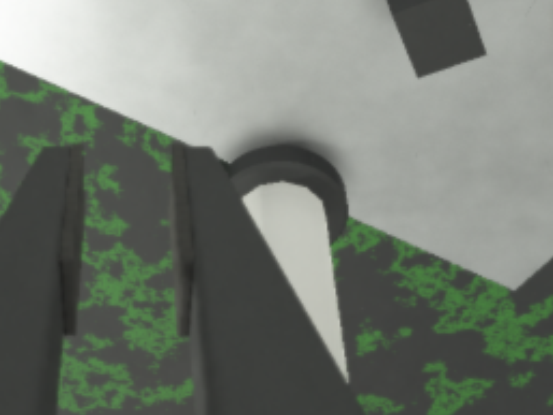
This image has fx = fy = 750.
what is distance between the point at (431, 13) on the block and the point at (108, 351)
167.3 centimetres
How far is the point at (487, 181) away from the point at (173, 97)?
21.5 centimetres
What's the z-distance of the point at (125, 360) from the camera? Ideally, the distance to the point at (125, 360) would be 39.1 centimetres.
194.4 centimetres
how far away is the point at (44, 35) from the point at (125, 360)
159 centimetres
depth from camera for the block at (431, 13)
39.5 centimetres
